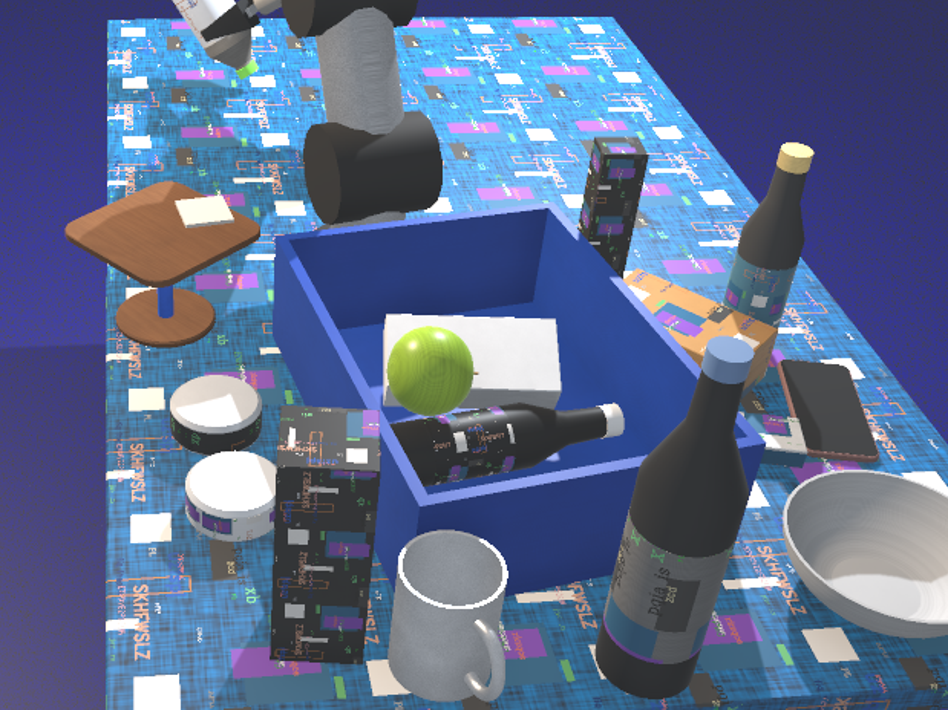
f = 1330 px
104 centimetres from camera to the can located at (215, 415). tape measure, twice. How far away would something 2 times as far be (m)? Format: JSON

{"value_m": 2.08}

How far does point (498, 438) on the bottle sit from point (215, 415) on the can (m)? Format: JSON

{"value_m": 0.22}

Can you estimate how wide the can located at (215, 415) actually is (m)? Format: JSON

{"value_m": 0.071}

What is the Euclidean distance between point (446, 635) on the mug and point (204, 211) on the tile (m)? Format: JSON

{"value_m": 0.48}

